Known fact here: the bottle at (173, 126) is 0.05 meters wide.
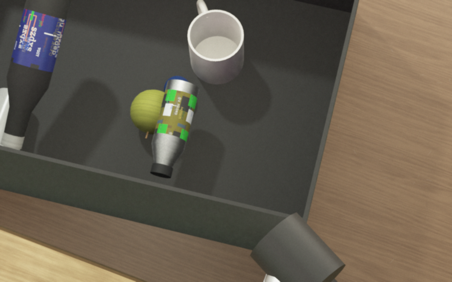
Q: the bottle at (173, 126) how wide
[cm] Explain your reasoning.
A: True size ≈ 5.0 cm (your figure)
Answer: 5.0 cm
